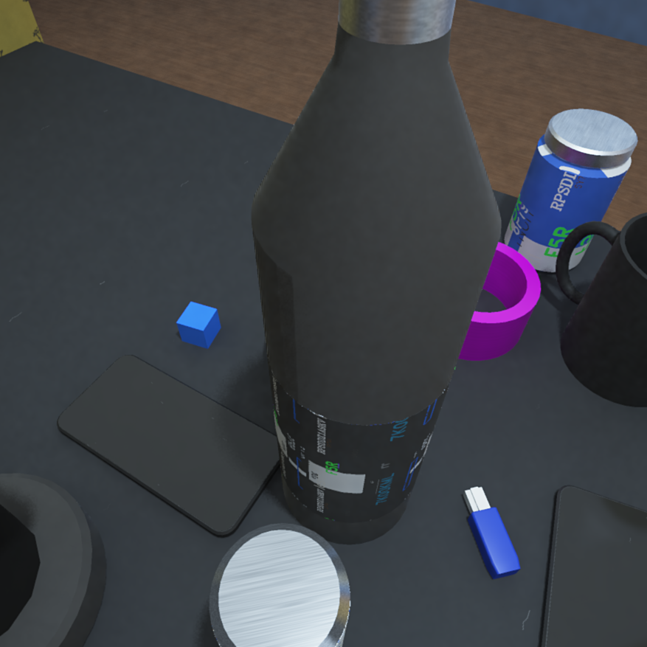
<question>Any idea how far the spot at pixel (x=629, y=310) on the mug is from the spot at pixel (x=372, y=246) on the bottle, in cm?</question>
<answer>Roughly 27.4 centimeters in a straight line.</answer>
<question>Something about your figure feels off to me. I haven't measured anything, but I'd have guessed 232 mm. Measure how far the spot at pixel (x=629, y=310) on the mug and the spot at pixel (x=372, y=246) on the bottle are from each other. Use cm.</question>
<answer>My estimate is 27.4 centimeters.</answer>
